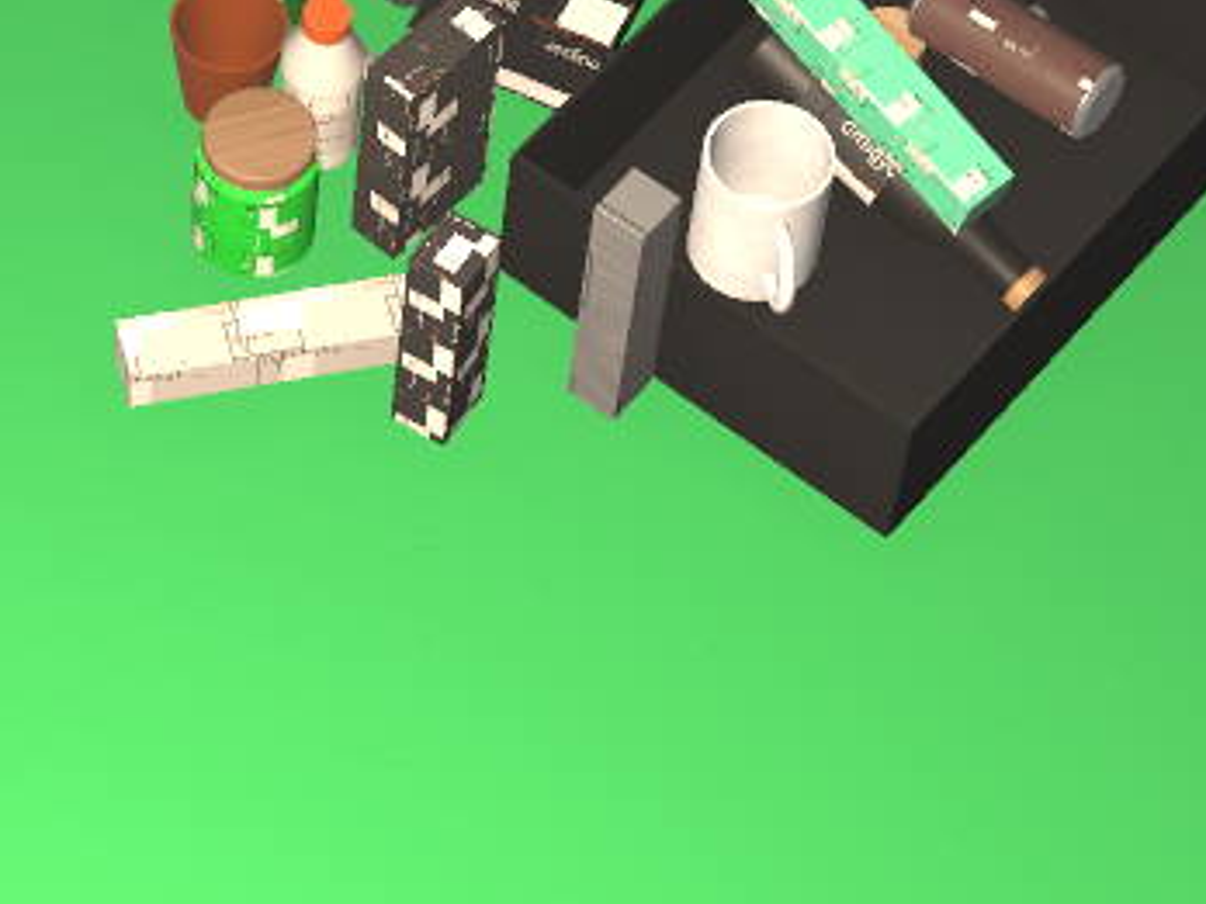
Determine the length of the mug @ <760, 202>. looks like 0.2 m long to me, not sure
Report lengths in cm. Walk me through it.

Distance ≈ 393.4 cm
Edge pixels: (741, 296), (779, 106)
Span in pixels = √((779 − 741)² + (296 − 106)²) = 194 px
Focal length ≈ 6420 px
Real span = distance × span in pixels / focal length = 393.4 × 194 / 6420 = 11.9 cm
